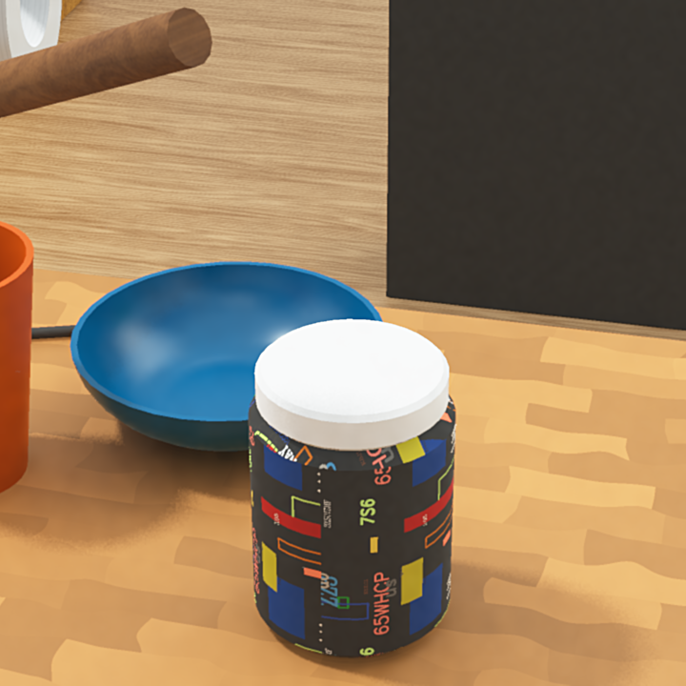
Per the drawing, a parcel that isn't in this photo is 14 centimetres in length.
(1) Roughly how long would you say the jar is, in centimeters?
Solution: 12.5 centimetres
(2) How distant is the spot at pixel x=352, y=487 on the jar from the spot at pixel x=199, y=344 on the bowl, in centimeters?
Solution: 24.7 centimetres
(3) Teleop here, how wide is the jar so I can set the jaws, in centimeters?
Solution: 7.4 centimetres
